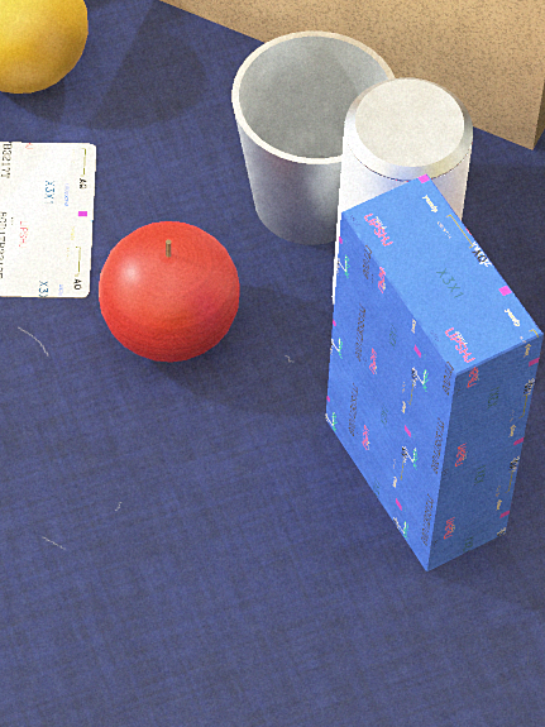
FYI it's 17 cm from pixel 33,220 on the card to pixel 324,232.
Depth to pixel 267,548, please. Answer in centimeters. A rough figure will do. The depth at pixel 267,548 is 150 cm.
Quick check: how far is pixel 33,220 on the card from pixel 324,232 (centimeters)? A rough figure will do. A straight line from pixel 33,220 on the card to pixel 324,232 would be 17 cm long.
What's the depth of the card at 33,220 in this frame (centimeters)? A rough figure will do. Measured from the camera, the card at 33,220 is 161 cm away.
